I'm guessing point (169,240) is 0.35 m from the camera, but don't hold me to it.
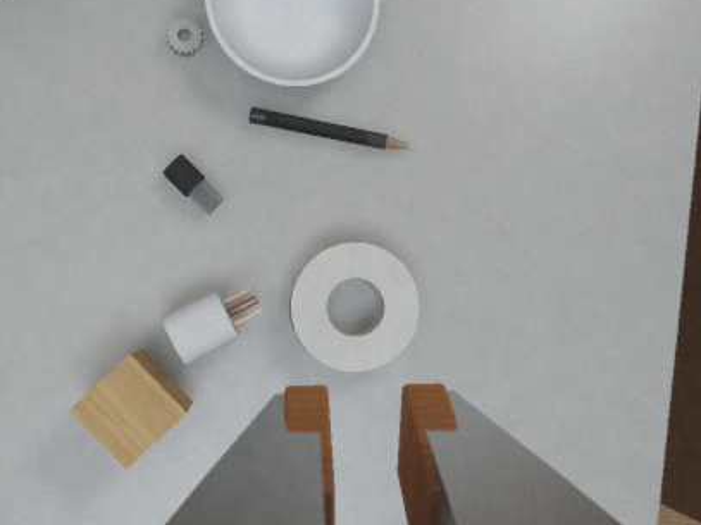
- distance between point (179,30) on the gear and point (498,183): 0.198 m
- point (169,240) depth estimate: 0.378 m
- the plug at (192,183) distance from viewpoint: 0.37 m
